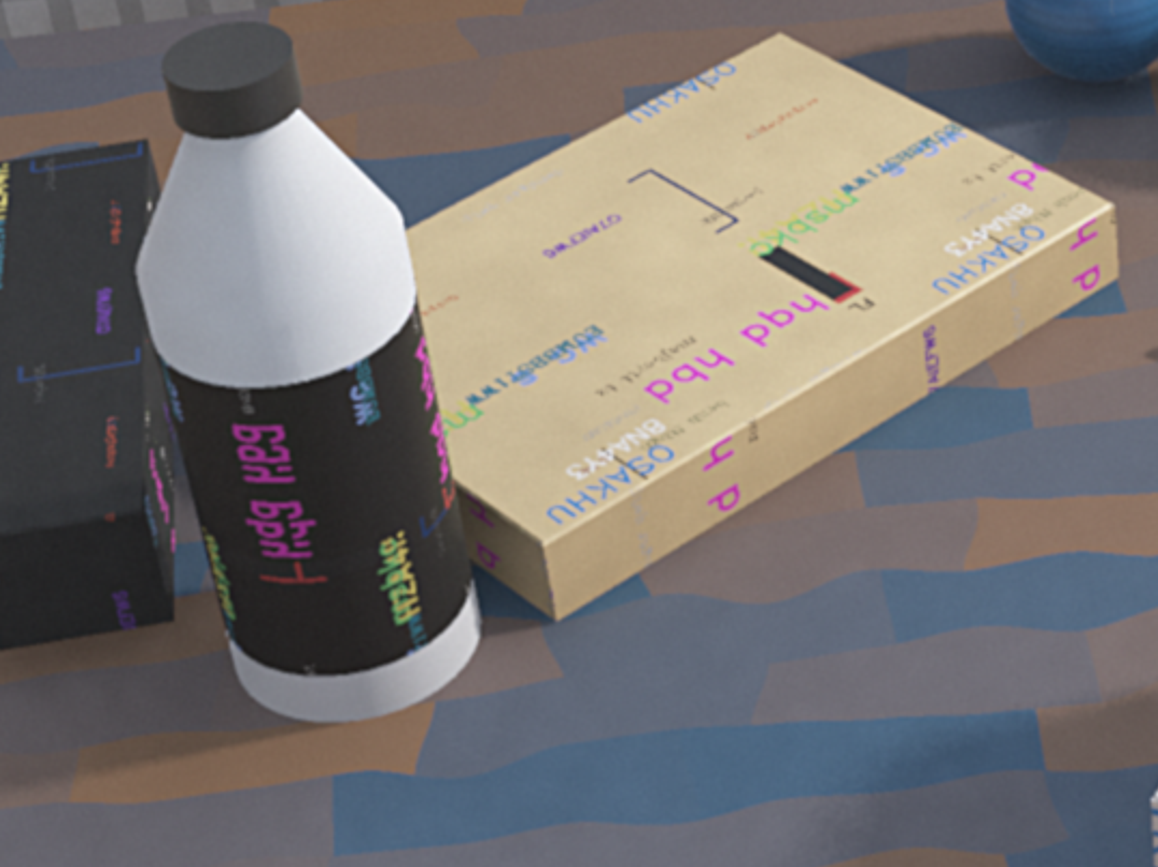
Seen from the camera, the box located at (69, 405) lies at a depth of 92.8 cm.
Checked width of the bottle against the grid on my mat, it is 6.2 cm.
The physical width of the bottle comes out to 6.2 cm.
